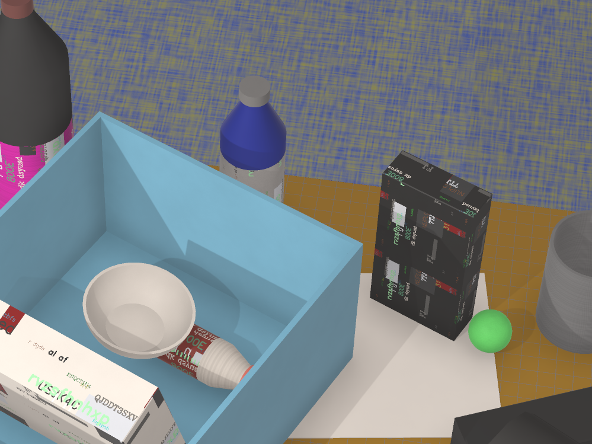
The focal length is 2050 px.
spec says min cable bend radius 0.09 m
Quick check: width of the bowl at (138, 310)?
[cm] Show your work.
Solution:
Depth: about 194.5 cm
Endpoints: (83, 310), (195, 310)
Apparent size = 195 - 83 = 112 px
Real size = depth * apparent size / focal length = 194.5 * 112 / 2050 = 10.6 cm
